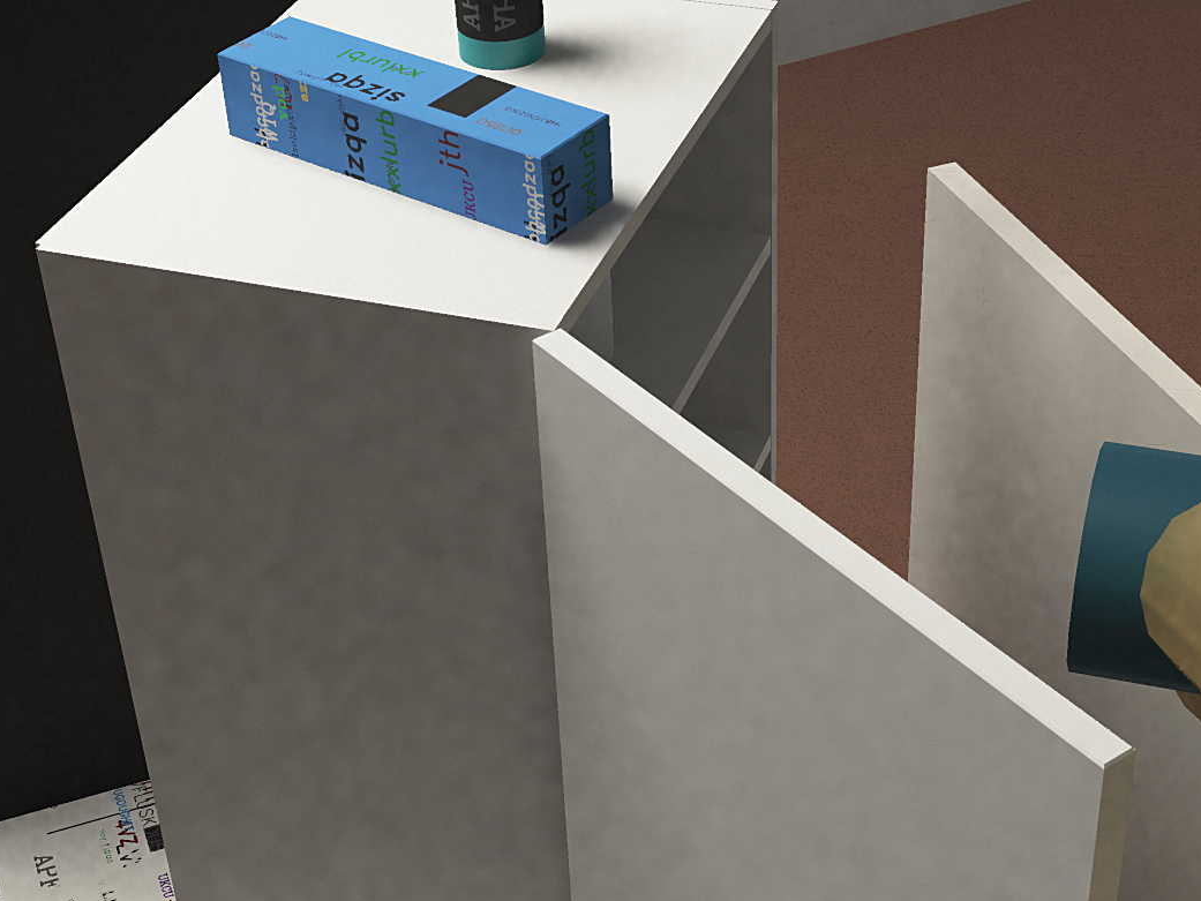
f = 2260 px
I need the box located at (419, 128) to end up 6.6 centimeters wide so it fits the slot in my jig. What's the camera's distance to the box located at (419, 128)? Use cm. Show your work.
True size ≈ 6.2 cm
Edges: (394, 192), (434, 61)
Size in pixels = √((434 - 394)² + (192 - 61)²) = 137 px
Depth = focal length × true size / size in pixels = 2260 × 6.2 / 137 = 102.3 cm
